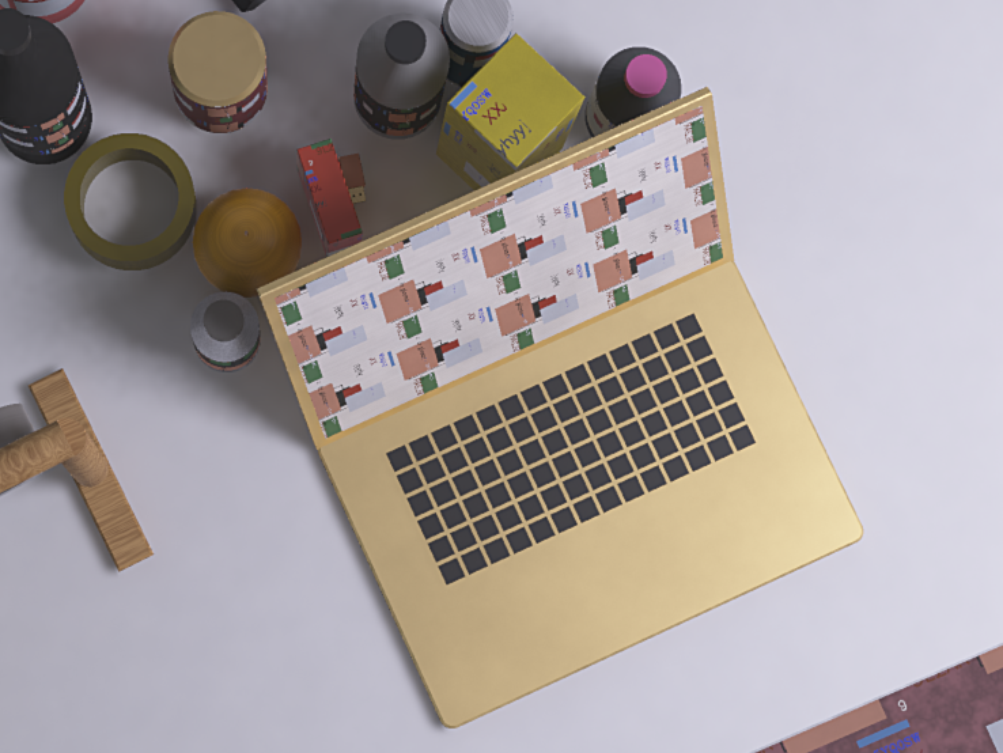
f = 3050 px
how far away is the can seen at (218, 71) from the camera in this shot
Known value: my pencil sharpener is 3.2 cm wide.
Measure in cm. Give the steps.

True span ≈ 7.2 cm
Edge pixels: (170, 72), (265, 72)
Span in the image = 265 − 170 = 95 px
Distance from the camera = focal length × true span ÷ span in the image = 3050 × 7.2 ÷ 95 = 231.2 cm
